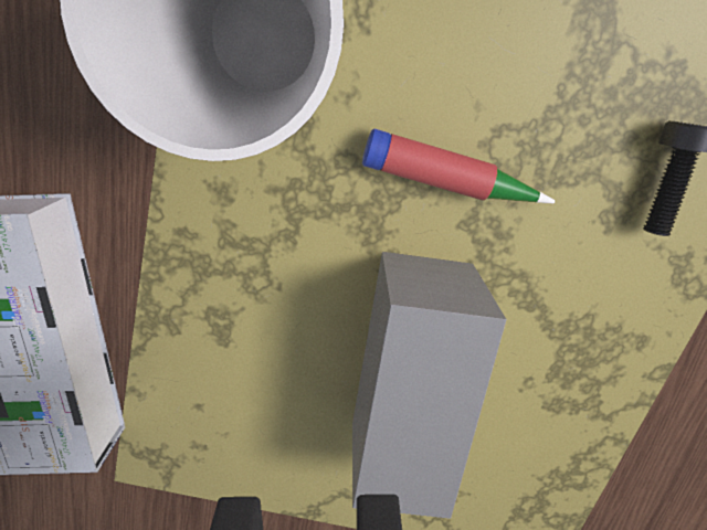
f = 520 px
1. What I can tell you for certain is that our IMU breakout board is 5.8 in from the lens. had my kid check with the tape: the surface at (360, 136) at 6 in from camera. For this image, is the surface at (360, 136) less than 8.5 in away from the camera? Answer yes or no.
Yes.
